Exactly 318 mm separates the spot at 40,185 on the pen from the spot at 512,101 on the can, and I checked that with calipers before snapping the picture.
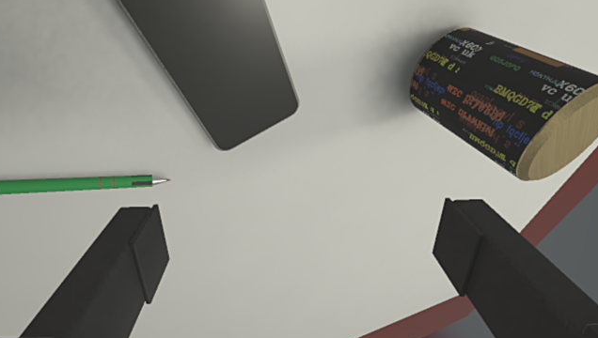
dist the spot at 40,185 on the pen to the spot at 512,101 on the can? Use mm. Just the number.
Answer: 318
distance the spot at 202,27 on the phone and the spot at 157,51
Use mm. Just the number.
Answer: 30
